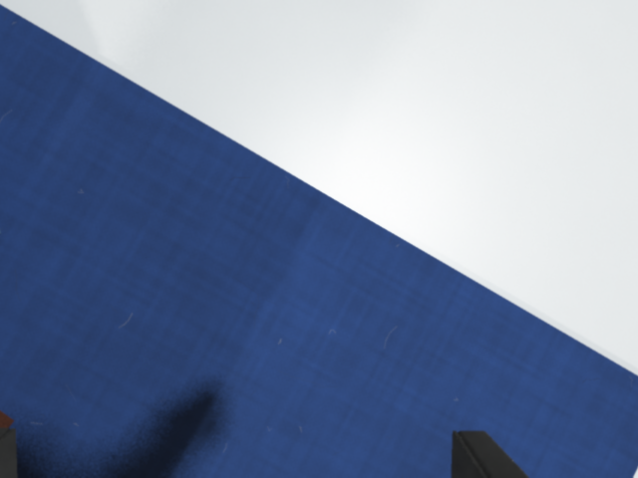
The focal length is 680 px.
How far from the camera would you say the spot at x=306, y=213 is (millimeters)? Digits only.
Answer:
285
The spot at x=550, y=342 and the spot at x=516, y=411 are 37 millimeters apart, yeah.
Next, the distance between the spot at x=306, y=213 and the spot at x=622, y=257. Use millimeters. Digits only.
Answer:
160
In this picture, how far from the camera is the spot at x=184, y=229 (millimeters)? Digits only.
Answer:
296
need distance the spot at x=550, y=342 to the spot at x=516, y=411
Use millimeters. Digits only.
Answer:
37
